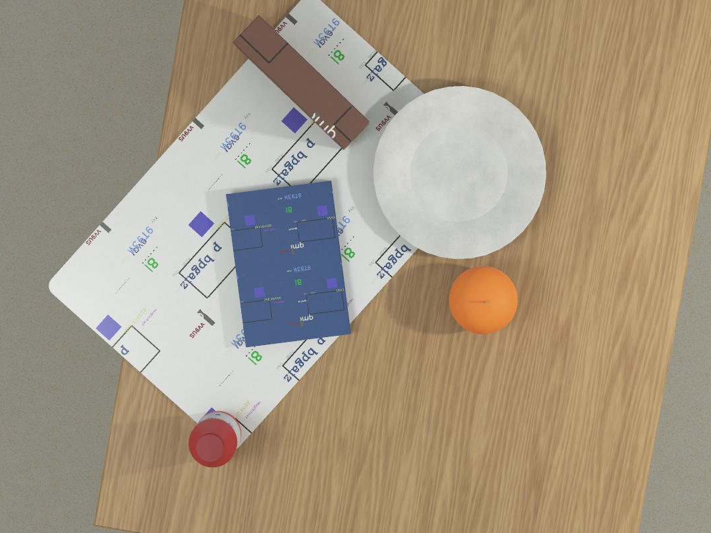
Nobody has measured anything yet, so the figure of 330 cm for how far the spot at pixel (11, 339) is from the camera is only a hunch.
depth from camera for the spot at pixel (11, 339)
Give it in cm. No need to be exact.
283 cm
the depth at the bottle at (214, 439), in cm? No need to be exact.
207 cm
